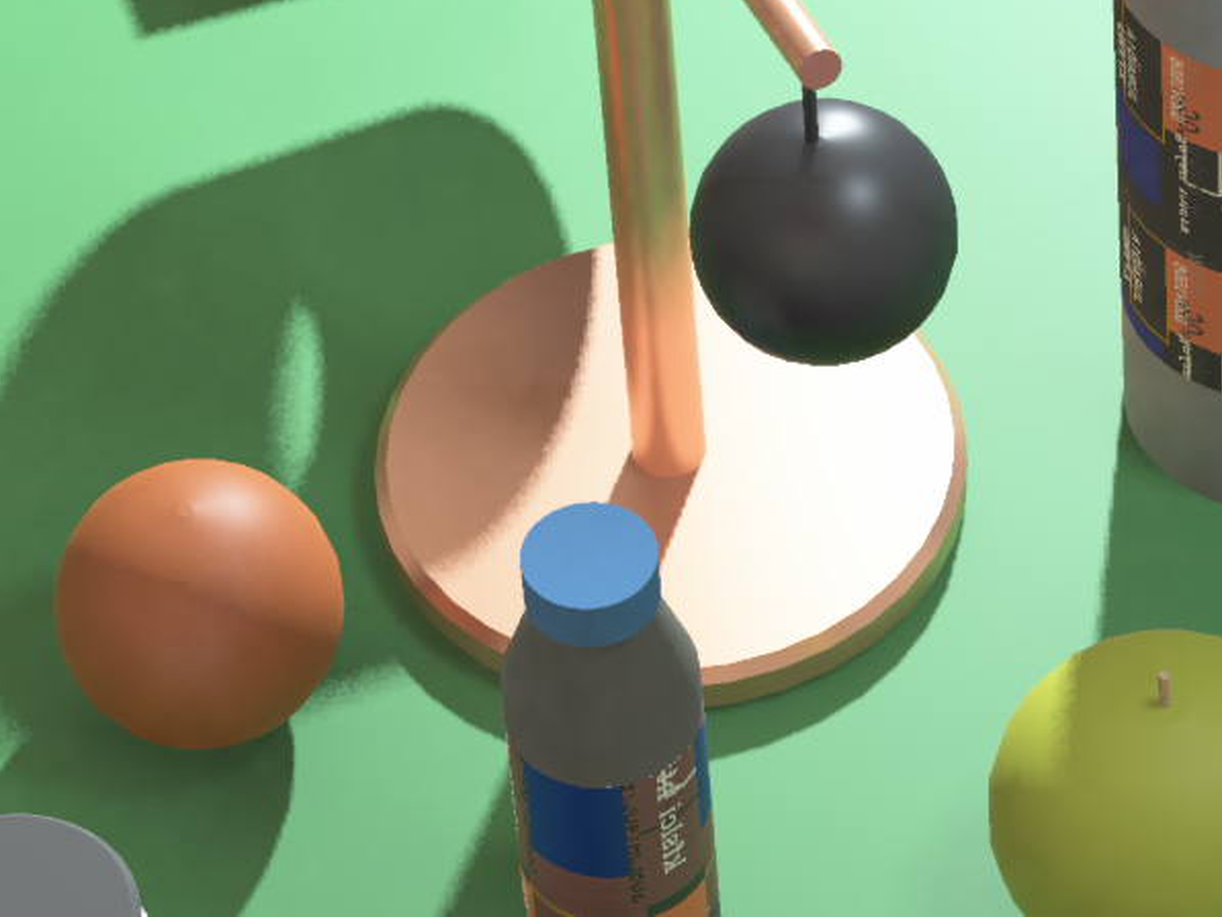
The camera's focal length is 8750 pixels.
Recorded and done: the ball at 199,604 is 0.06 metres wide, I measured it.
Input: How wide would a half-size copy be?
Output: 0.03 metres
